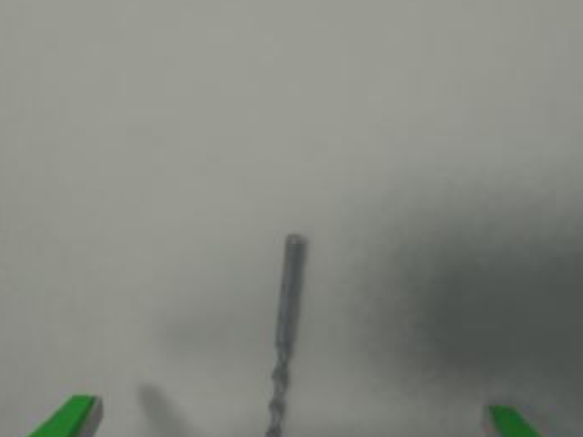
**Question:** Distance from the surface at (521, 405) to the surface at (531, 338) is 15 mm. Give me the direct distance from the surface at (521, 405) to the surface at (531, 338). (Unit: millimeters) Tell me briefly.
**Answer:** 15 mm, as you mentioned.

